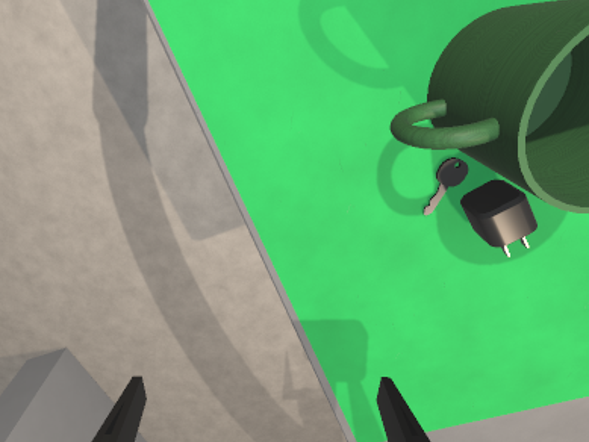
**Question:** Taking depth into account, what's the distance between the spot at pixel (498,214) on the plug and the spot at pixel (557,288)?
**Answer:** approximately 12.9 cm

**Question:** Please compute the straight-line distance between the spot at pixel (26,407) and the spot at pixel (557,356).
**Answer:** approximately 137.5 cm

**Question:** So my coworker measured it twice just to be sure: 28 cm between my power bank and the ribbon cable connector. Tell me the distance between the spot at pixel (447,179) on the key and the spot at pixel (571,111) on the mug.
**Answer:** approximately 7.6 cm

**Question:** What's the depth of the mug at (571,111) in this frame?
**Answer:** approximately 24.3 cm

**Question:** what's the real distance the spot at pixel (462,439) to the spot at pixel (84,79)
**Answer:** approximately 106.8 cm

